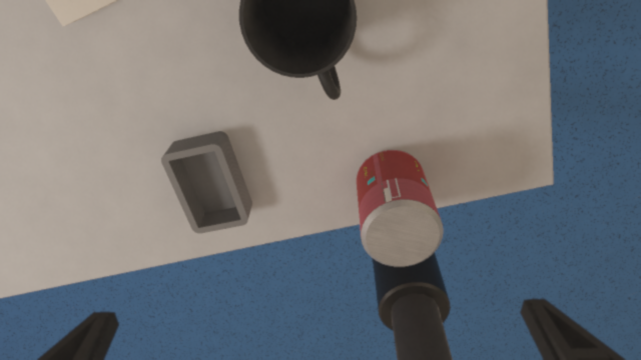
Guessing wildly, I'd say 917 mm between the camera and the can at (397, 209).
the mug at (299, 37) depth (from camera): 442 mm
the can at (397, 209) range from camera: 408 mm
